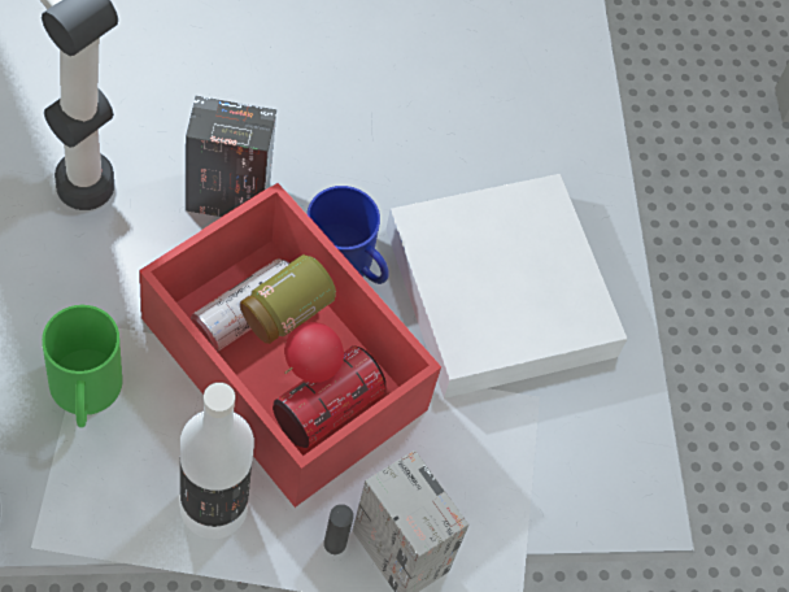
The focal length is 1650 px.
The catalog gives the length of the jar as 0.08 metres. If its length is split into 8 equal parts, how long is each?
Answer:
Going by the figure you gave, it's 0.01 metres.
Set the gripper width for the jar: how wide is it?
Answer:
0.05 metres wide.
